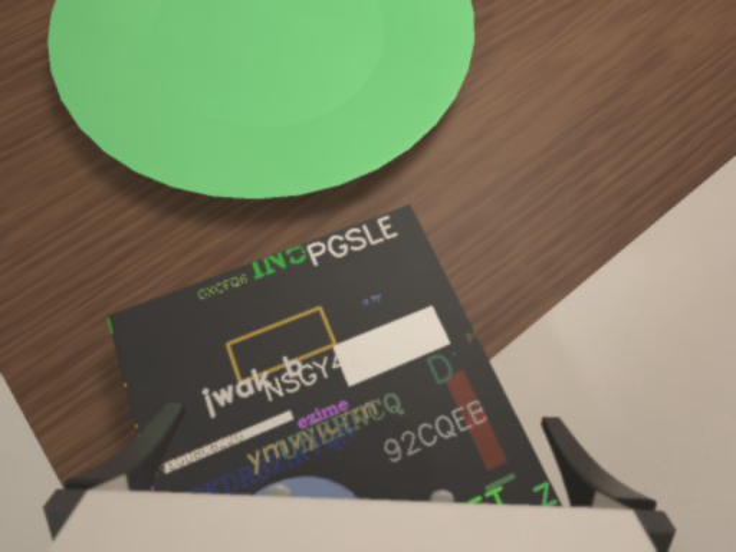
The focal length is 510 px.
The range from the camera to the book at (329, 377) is 20.8 cm.
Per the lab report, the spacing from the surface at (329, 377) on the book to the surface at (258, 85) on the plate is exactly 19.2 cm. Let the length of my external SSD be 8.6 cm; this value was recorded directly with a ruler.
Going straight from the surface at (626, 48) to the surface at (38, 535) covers 43.3 cm.
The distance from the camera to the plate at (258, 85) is 31.5 cm.
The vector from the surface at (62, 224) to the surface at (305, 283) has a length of 15 cm.
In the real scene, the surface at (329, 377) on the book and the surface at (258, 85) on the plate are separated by 19.2 cm, point to point.
